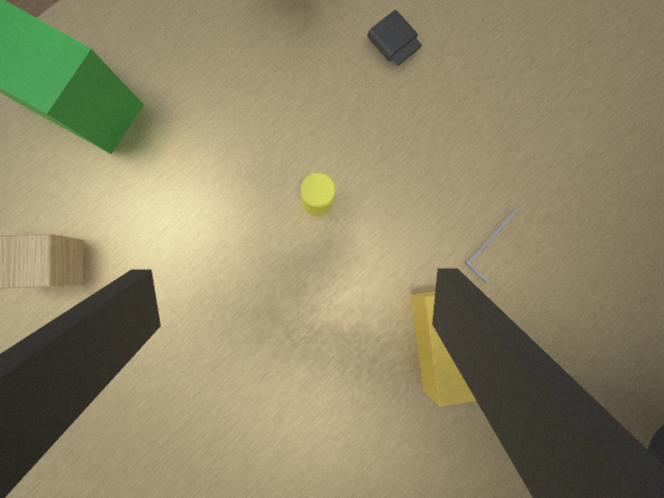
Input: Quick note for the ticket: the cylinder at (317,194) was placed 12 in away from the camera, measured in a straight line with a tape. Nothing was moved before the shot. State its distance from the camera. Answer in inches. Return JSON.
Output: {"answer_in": 12}
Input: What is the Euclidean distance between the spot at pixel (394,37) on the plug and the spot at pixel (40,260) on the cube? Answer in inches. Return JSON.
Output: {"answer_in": 15.5}
